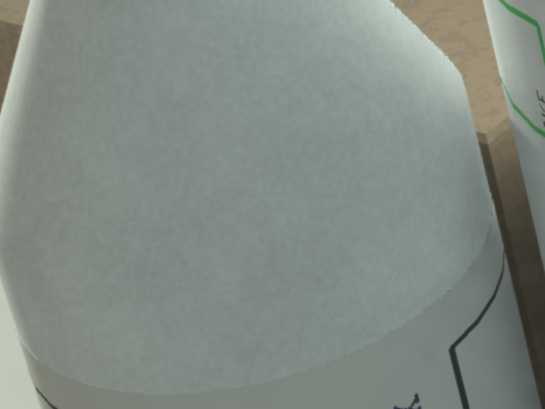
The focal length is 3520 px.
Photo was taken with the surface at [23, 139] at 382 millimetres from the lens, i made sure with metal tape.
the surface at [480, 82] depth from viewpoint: 425 millimetres.
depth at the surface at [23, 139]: 382 millimetres.
